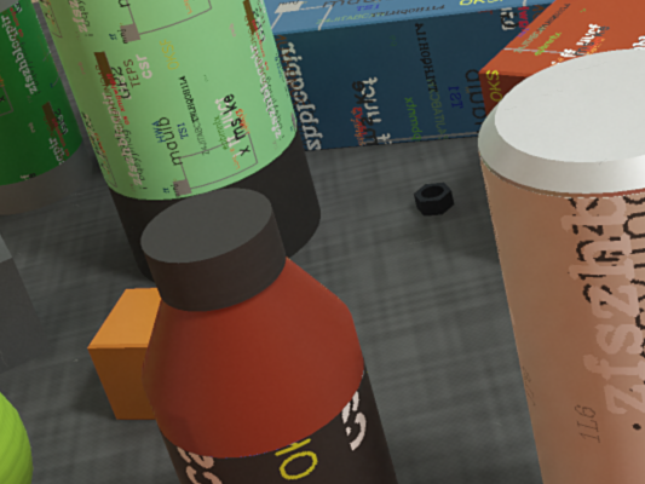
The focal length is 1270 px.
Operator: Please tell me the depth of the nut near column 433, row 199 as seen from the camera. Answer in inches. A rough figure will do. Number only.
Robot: 19
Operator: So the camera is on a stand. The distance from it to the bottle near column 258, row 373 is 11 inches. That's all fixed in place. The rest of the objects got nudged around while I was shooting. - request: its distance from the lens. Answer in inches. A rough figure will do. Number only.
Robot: 11
